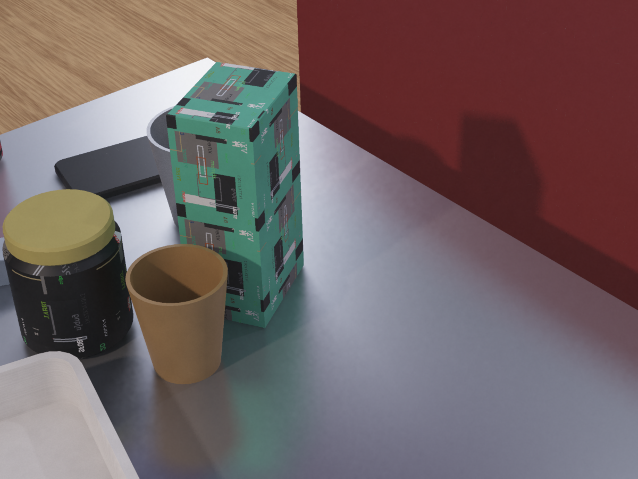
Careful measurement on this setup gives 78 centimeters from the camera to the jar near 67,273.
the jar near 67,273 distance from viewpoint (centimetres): 78
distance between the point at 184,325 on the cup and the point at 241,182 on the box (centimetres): 11
